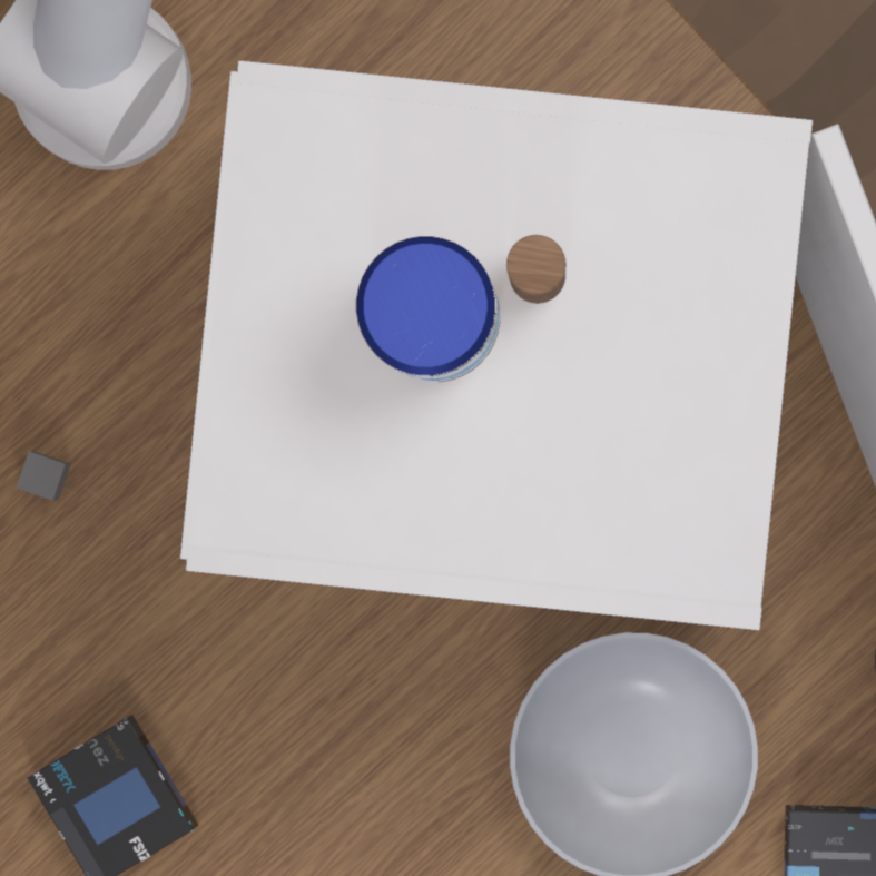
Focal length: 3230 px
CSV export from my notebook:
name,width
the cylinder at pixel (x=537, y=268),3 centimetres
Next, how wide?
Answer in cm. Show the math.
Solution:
Physical size = 3.0 cm, as given
Answer: 3.0 cm
